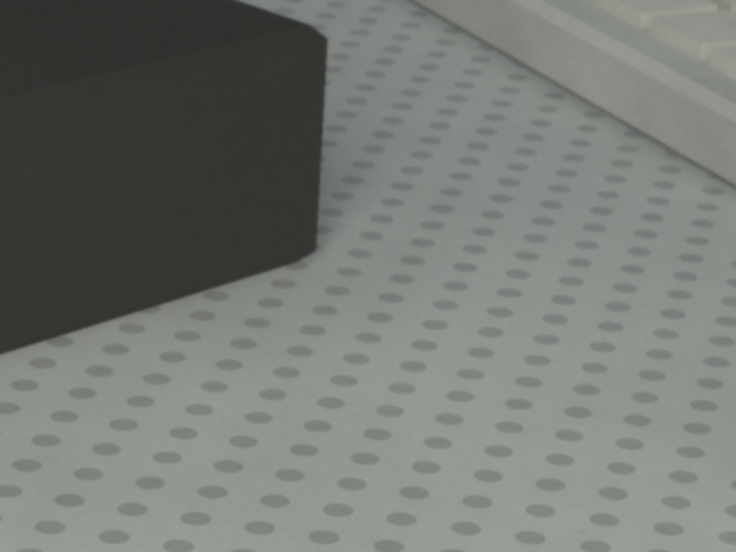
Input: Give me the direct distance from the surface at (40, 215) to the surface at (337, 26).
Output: approx. 17 cm
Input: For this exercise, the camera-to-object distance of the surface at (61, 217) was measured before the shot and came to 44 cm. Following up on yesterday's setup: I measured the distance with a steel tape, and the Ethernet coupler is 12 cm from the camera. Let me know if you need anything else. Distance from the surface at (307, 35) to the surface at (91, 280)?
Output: approx. 5.1 cm
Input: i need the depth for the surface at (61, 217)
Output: 44 cm
